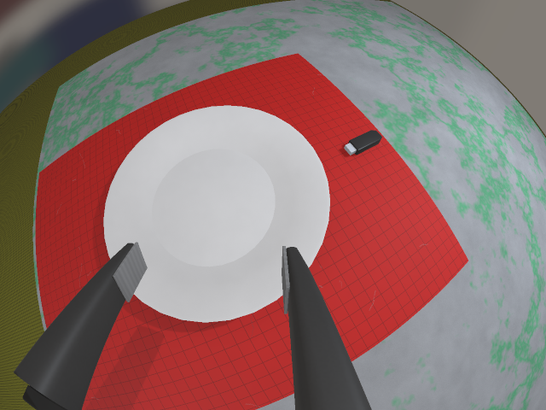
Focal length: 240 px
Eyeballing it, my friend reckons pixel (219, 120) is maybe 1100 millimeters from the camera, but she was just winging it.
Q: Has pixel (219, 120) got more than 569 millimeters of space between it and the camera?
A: No.
